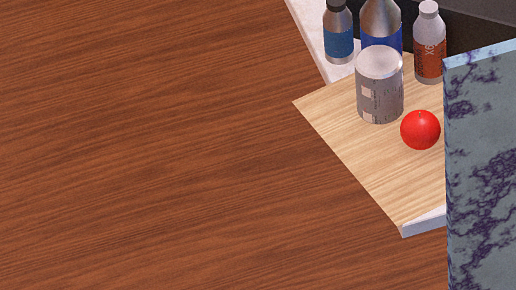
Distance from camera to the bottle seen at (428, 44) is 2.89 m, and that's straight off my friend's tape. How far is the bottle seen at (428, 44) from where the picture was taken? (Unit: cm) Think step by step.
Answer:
Depth = 289.0 cm (given)
Answer: 289.0 cm
